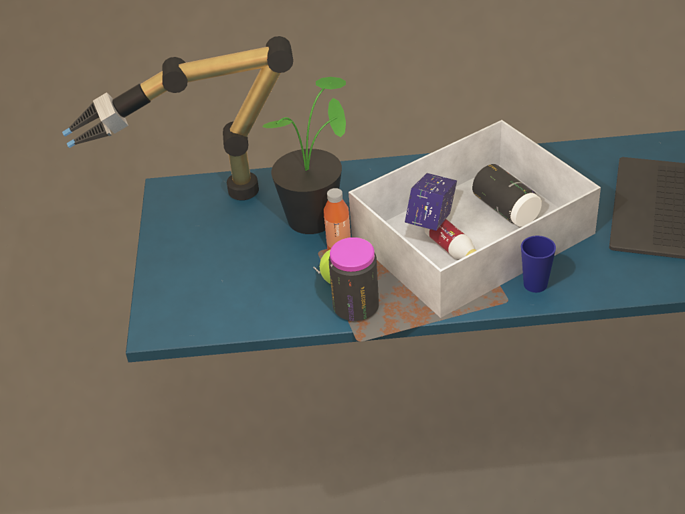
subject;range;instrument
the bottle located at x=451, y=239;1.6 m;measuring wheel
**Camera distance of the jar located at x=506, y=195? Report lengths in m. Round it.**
1.6 m

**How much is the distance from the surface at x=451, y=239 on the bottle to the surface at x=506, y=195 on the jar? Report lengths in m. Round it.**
0.1 m

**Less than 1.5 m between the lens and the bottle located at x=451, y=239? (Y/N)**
N

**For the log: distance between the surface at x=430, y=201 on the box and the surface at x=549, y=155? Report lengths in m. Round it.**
0.2 m

